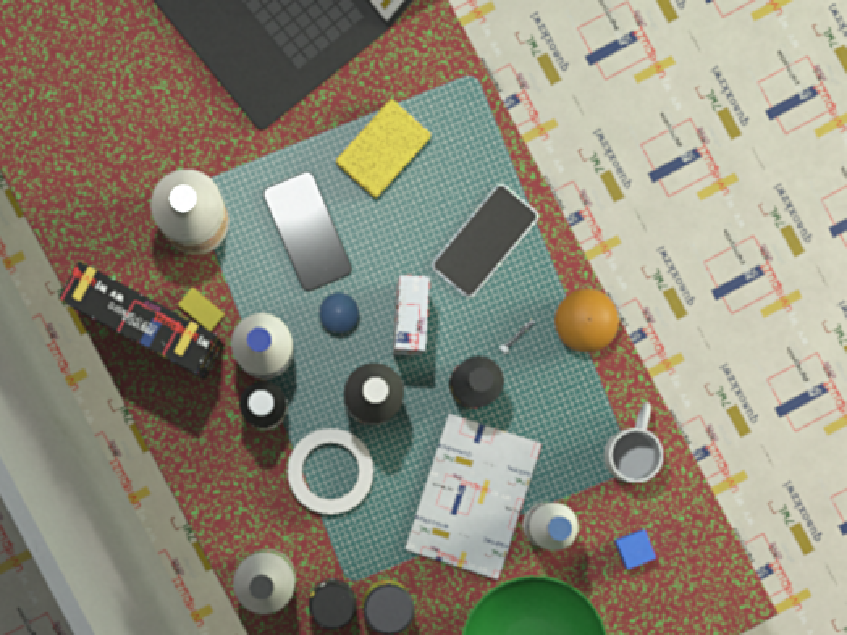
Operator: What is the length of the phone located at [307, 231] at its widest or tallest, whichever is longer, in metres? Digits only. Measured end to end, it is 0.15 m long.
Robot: 0.15
